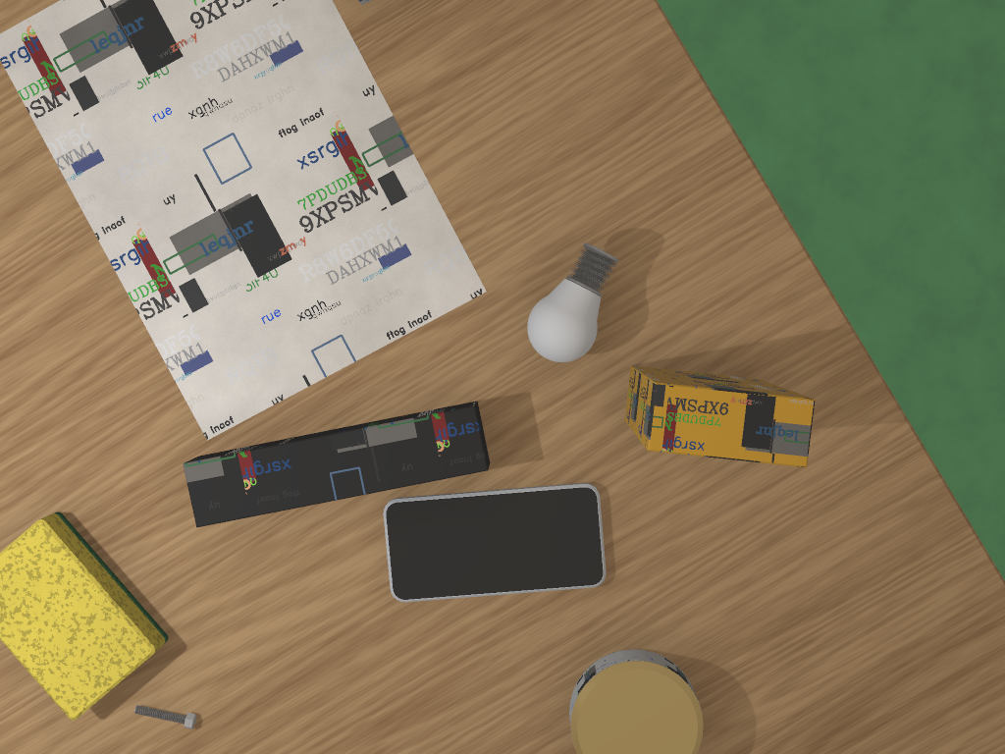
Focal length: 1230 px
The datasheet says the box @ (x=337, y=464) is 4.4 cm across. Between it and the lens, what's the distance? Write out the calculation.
Actual size = 4.4 cm (as stated)
Endpoints: (329, 430), (343, 498)
Size in the image = √((343 − 329)² + (498 − 430)²) = 69 px
Depth = focal length × actual size / size in the image = 1230 × 4.4 / 69 = 78.4 cm
